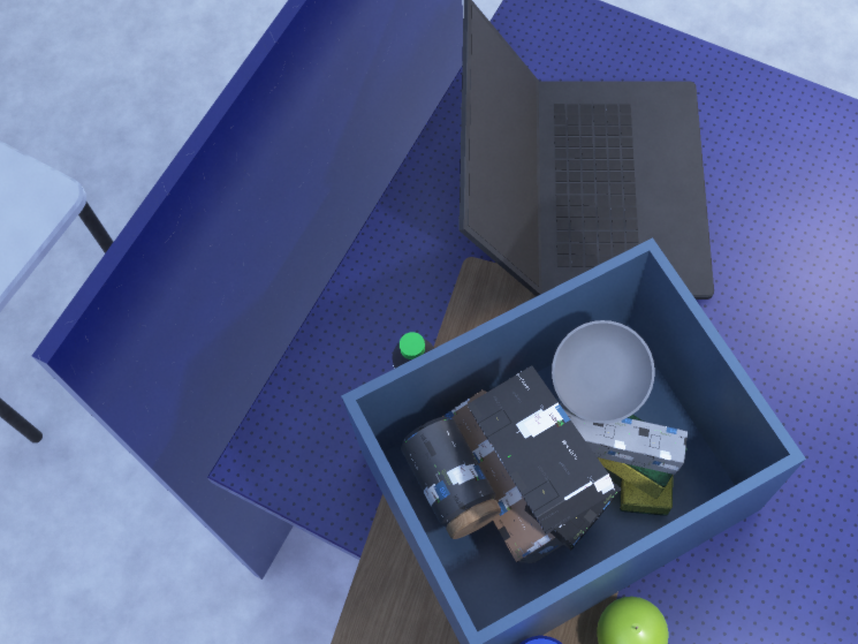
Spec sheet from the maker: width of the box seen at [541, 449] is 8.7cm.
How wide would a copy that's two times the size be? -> 17.4cm
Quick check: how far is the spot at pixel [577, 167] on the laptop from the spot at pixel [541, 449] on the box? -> 51.6cm
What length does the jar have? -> 13.2cm
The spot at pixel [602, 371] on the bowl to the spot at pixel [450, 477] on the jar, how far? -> 21.4cm
